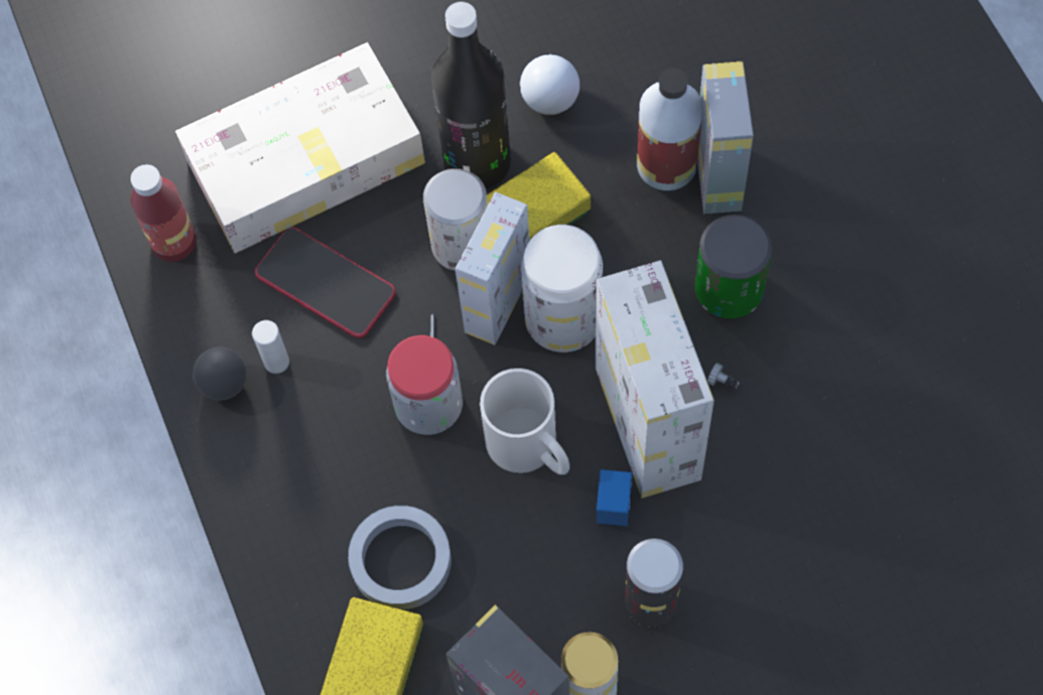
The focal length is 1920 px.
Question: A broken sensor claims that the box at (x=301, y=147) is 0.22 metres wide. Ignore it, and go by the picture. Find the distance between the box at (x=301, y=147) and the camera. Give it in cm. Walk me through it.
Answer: Physical span ≈ 15.0 cm
Edges: (274, 85), (331, 206)
Span in pixels = √((331 - 274)² + (206 - 85)²) = 134 px
Depth = focal length × physical span / span in pixels = 1920 × 15.0 / 134 = 214.9 cm
